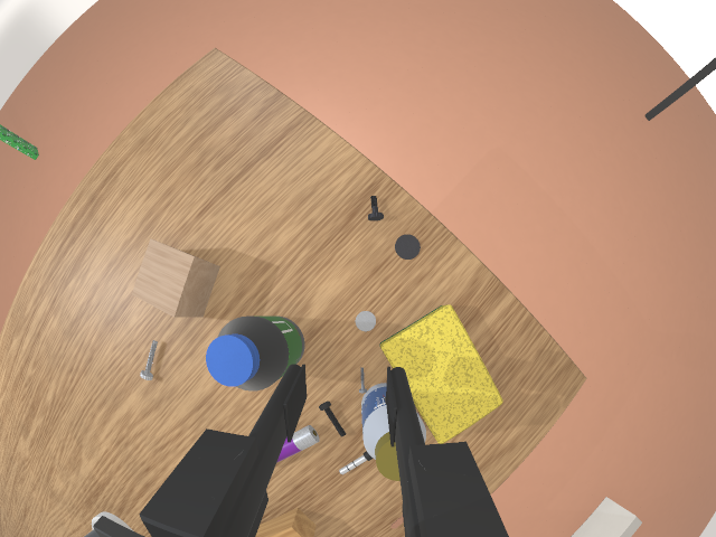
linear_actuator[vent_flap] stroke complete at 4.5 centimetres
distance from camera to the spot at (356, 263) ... 28.3 centimetres
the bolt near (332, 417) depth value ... 25.4 centimetres
